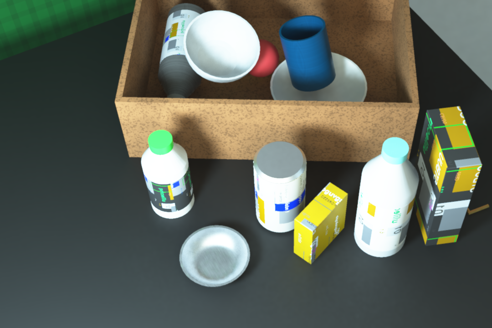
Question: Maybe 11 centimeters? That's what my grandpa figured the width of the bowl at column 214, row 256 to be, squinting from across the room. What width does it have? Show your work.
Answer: Depth ≈ 100.0 cm
Edges: (179, 256), (249, 256)
Size in pixels = 249 − 179 = 70 px
Focal length ≈ 780 px
Real size = depth × size in pixels / focal length = 100.0 × 70 / 780 = 9.0 cm
